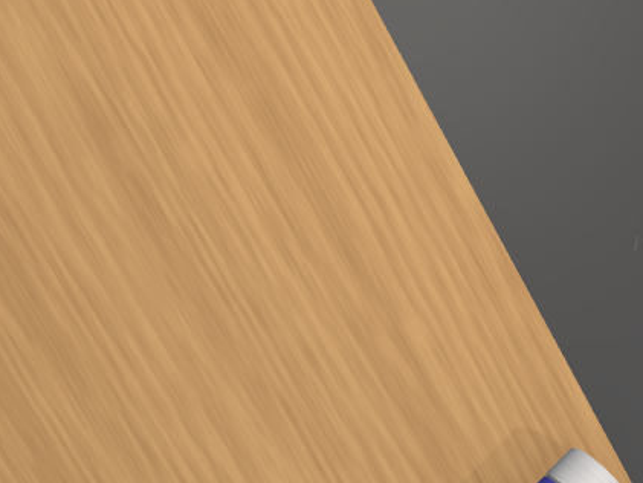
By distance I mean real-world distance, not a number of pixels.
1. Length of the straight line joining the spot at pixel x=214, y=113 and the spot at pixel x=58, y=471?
11.6 cm.
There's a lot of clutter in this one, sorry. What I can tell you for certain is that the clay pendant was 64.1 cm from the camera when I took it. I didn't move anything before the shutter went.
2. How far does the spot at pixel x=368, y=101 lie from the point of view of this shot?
23.2 cm.
